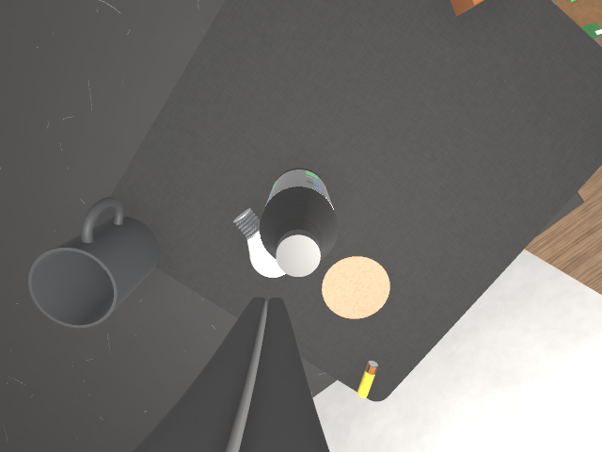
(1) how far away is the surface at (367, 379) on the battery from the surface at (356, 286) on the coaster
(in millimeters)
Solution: 131 mm
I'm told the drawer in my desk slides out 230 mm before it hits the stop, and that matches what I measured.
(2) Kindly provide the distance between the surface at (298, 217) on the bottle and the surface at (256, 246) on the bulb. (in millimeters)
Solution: 152 mm
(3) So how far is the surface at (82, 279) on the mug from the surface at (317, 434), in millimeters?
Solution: 441 mm
